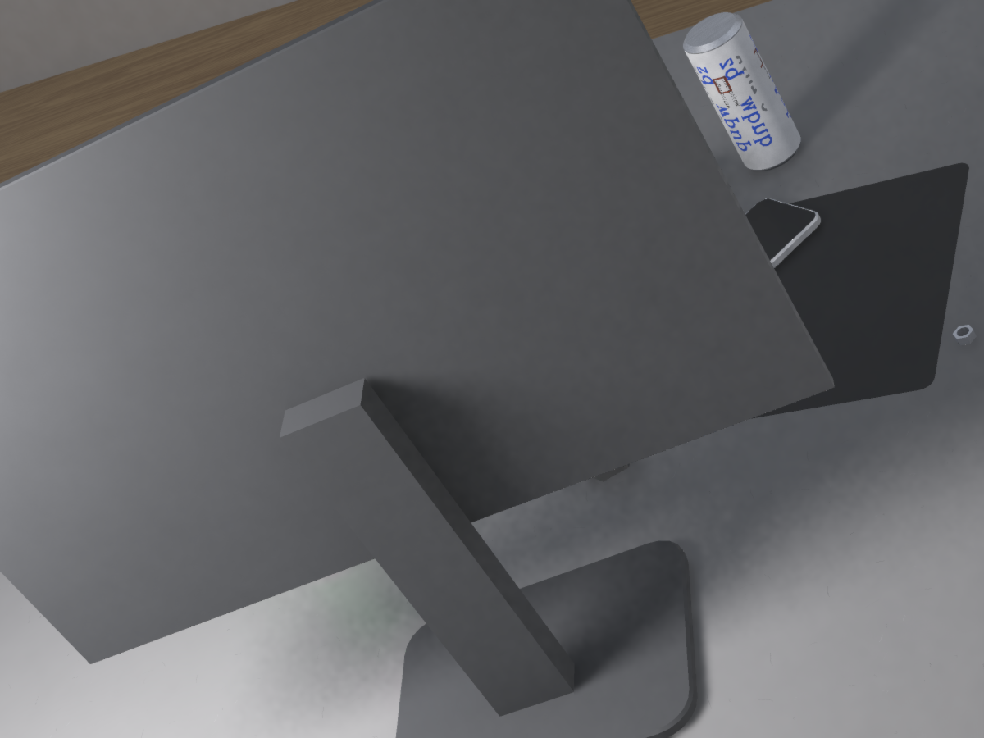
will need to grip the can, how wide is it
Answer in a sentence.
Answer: The true width of the can is 5.2 centimetres.
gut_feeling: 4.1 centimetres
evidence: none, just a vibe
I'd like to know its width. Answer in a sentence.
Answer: For the can, the width is 5.2 centimetres.
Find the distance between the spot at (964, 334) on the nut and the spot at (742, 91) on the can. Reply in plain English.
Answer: Straight-line distance, the spot at (964, 334) on the nut to the spot at (742, 91) on the can: 33.1 centimetres.
